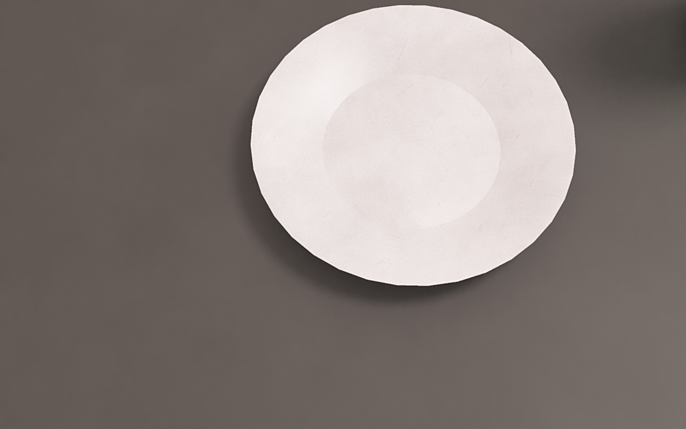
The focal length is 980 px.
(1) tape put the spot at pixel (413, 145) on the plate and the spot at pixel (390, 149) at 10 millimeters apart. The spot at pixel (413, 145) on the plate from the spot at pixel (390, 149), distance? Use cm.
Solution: 1
